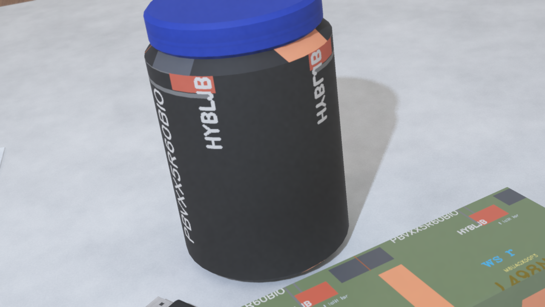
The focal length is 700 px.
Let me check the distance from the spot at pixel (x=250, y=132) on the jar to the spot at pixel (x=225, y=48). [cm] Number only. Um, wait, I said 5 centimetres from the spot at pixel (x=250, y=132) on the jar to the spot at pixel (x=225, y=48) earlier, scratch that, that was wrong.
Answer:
4
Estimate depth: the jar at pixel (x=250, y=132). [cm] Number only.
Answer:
29
